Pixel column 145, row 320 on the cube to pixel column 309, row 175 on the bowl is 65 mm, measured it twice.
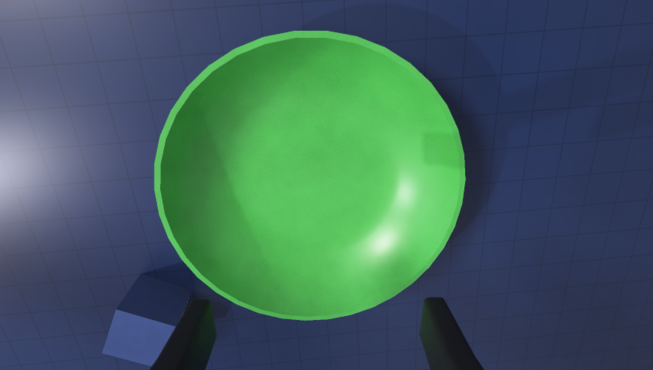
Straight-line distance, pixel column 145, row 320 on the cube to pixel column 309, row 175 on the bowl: 65 mm.
